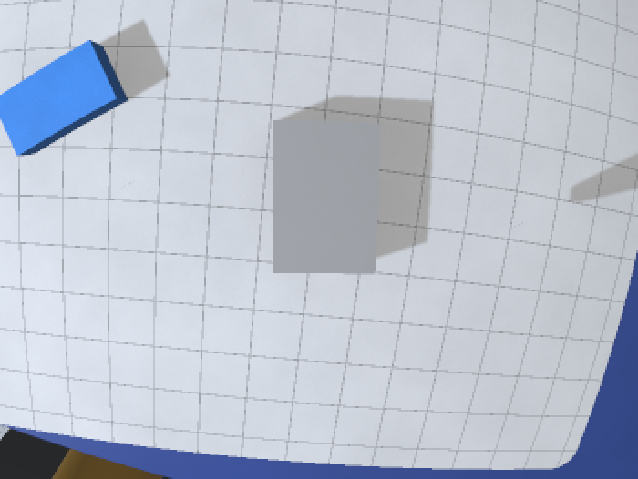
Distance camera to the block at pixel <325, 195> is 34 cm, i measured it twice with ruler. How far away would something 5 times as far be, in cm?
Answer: 170
